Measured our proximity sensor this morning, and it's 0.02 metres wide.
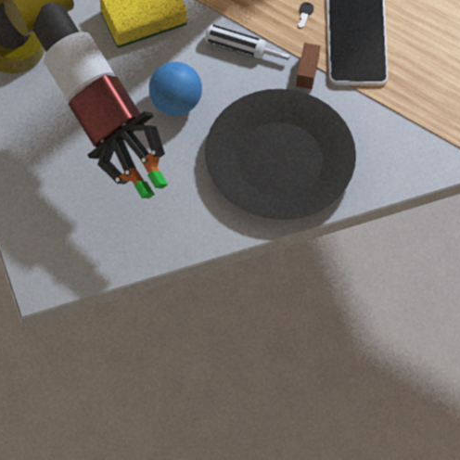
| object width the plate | 0.18 metres. |
